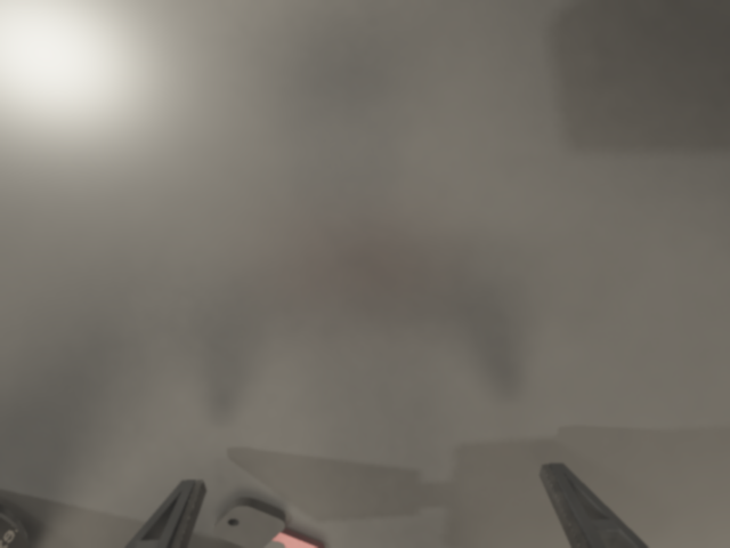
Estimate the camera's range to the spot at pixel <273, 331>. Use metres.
0.106m

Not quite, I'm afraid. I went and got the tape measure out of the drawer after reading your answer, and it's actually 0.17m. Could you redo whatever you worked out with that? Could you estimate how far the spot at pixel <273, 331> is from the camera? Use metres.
0.17m

